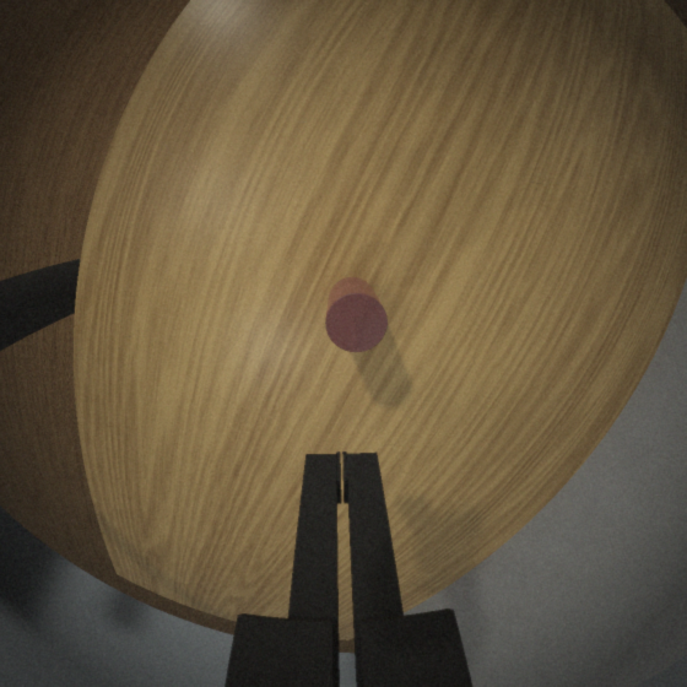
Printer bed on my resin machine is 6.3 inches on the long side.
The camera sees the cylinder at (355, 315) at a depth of 6.1 inches.
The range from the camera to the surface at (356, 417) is 9.6 inches.
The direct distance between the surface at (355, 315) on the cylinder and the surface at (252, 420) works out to 5.7 inches.
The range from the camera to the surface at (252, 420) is 9.6 inches.
